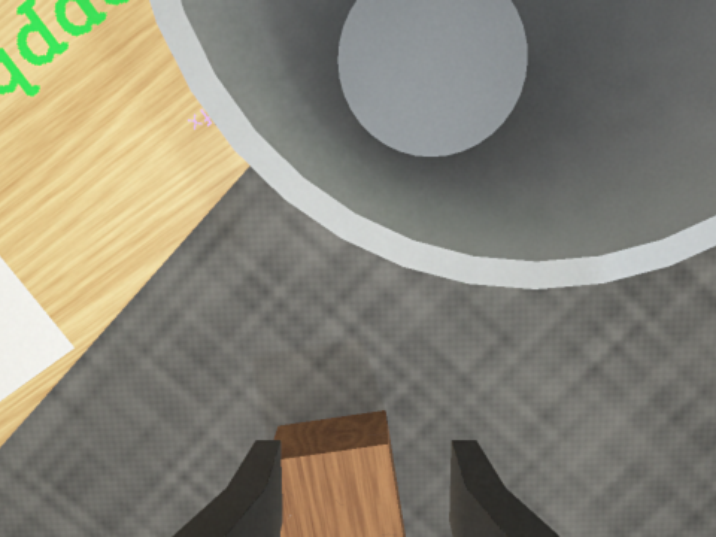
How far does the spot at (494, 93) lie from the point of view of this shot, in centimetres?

16.4cm

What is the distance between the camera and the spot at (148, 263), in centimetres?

17.9cm

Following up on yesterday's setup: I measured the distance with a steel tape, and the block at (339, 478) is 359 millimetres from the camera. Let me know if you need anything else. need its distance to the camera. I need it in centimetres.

35.9cm

